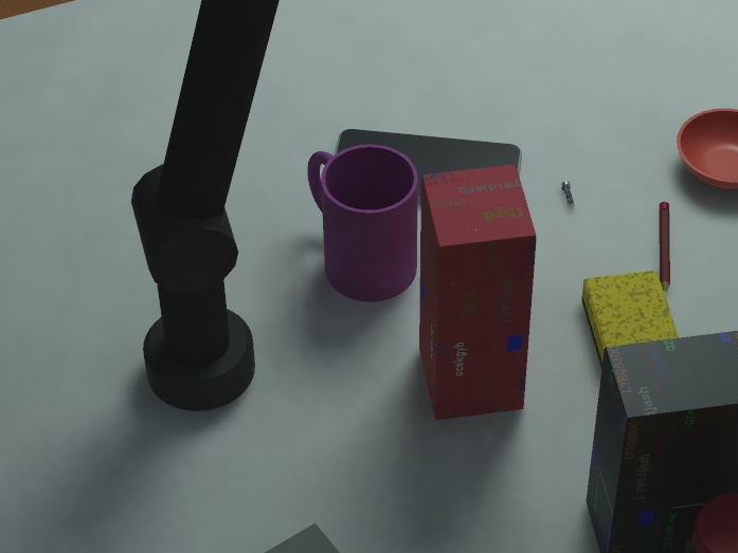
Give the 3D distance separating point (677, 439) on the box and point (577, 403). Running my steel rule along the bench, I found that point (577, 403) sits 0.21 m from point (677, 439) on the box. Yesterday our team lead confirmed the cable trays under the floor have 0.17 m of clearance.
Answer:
0.21 m.
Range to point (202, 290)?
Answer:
1.38 m.
